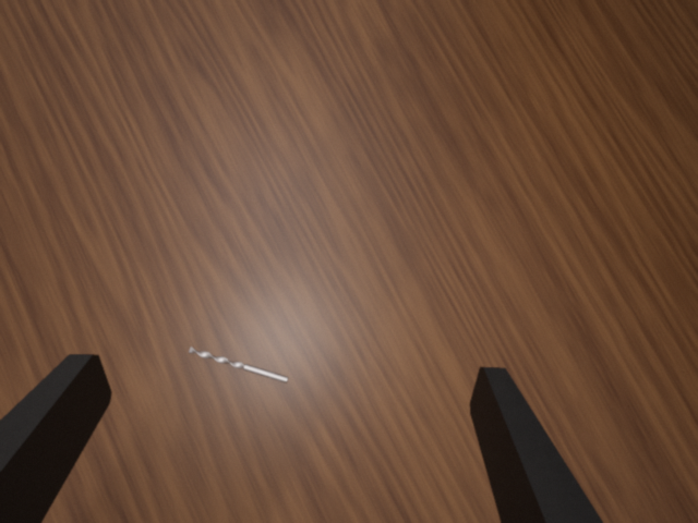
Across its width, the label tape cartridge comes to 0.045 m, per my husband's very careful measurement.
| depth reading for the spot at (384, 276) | 0.3 m. |
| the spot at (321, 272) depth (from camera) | 0.3 m. |
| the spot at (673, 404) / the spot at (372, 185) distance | 0.28 m. |
